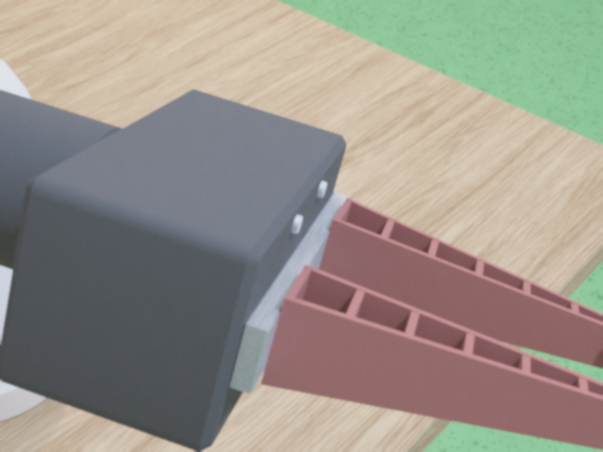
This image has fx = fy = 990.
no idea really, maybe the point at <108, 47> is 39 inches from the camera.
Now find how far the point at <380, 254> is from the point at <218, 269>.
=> About 3.4 inches
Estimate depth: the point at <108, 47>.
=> About 43.9 inches
